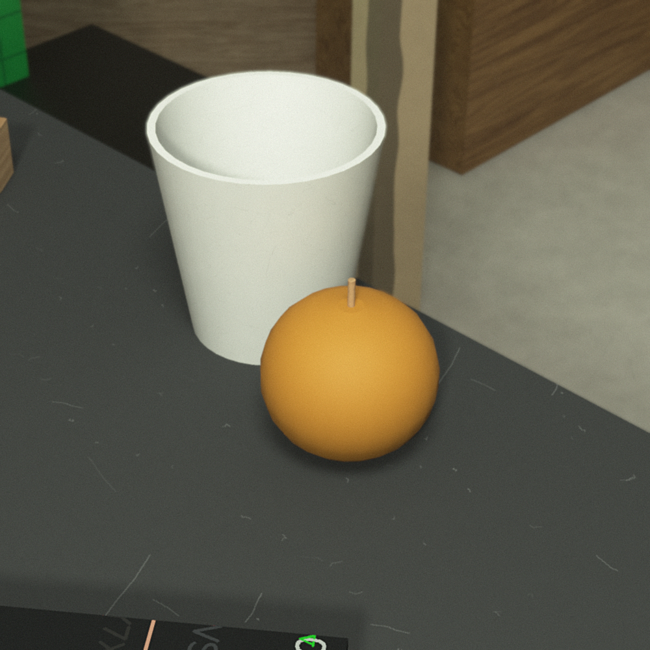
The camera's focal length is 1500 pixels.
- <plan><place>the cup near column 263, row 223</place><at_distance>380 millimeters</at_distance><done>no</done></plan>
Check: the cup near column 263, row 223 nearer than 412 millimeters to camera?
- no
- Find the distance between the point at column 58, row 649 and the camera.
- 408 millimeters
